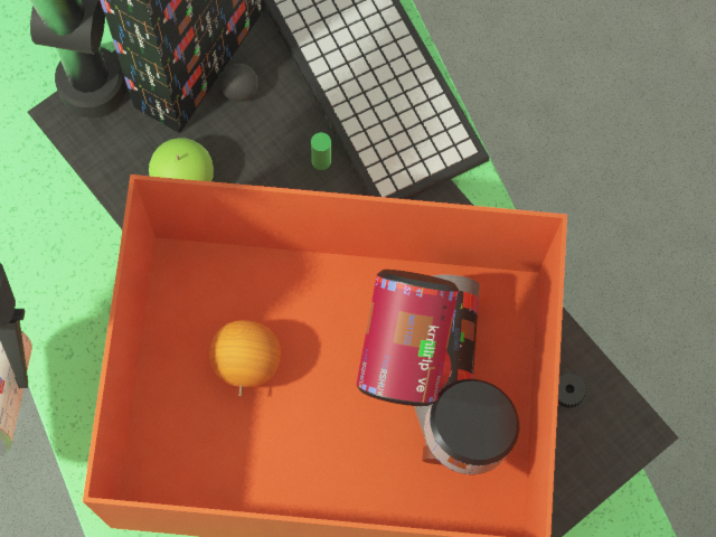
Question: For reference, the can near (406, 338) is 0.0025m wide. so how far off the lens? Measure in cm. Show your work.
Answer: 0.0025m can't be right, so I'll go by the picture.
Real span ≈ 7.3 cm
Opposite edges: (365, 330), (447, 346)
Span in the image = sqrt((447 - 365)^2 + (346 - 330)^2) = 84 px
Focal length ≈ 1490 px
Distance = focal length * real span / span in the image = 1490 * 7.3 / 84 = 129.5 cm
